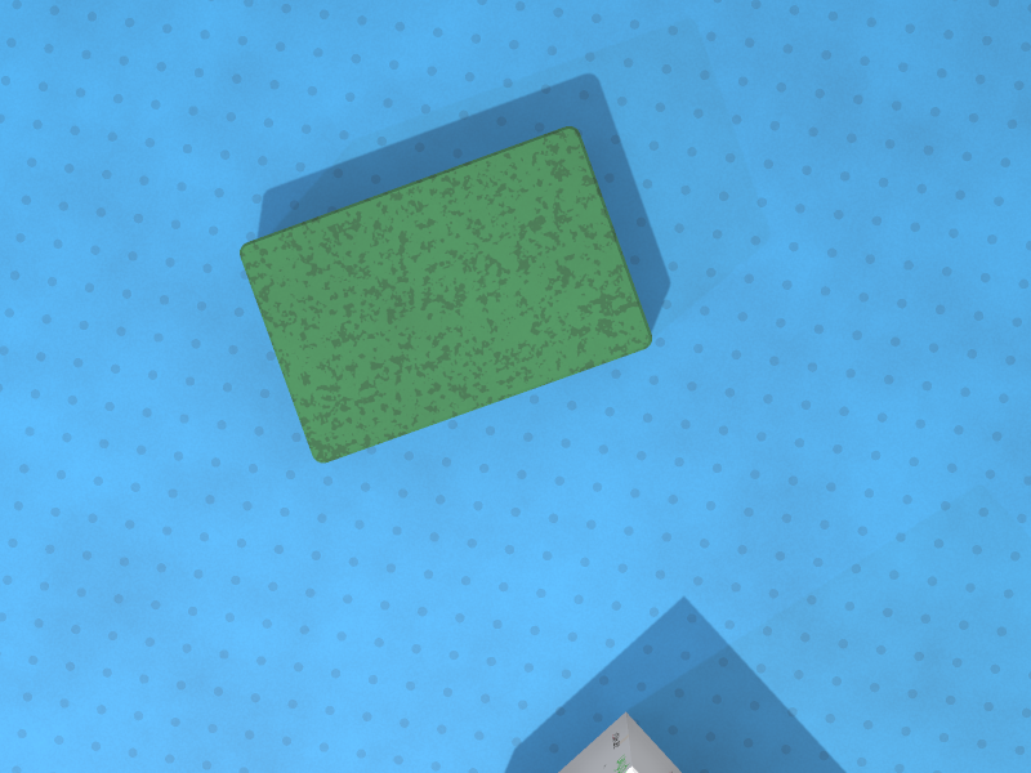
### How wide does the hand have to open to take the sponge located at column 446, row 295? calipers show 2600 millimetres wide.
It looks closer to 72 millimetres, so I'd double-check that 2600 millimetres.

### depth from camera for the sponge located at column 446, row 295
About 572 millimetres from the camera.

